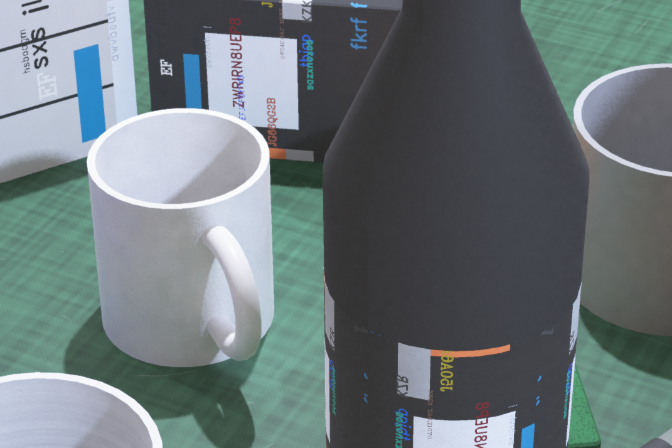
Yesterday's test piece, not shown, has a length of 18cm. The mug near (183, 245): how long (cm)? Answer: 10.4
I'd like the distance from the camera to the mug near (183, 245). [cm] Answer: 73.1
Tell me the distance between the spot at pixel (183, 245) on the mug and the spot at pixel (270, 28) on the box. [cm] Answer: 15.2
